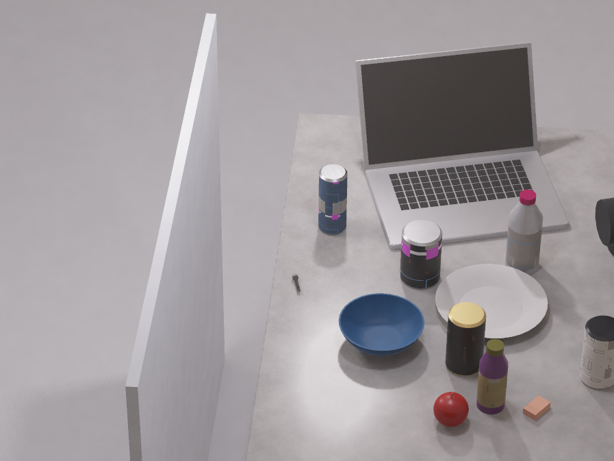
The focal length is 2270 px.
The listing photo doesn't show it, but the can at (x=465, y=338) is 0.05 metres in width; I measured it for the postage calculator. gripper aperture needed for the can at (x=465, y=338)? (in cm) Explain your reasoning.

True size = 5.0 cm (your figure)
Answer: 5.0 cm
